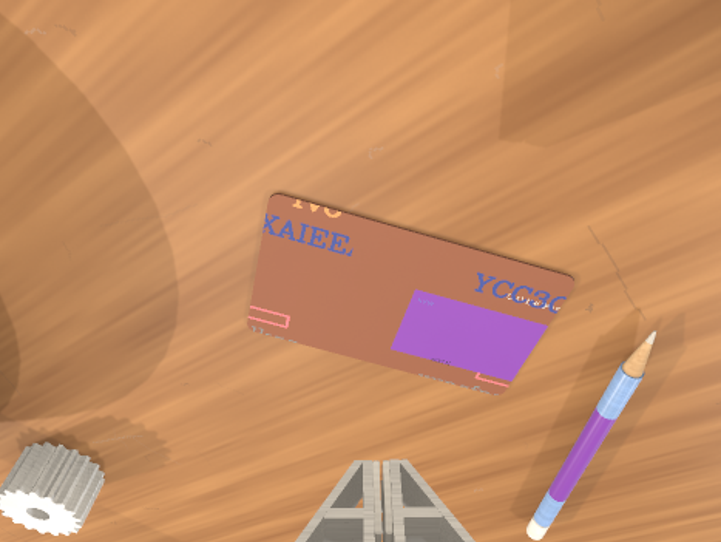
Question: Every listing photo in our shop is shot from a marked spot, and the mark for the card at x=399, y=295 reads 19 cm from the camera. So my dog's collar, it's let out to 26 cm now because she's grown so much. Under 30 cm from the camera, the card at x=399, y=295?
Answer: yes

